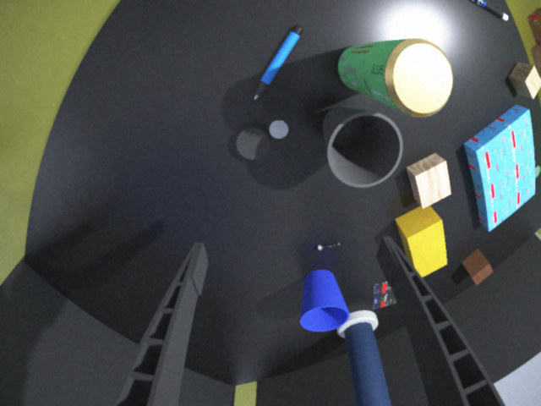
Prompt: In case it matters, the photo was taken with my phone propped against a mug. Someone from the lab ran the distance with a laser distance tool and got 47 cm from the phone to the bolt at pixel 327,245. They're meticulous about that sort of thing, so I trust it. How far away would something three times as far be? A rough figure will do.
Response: 141 cm.

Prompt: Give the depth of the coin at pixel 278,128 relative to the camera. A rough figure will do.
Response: Approx. 36 cm.

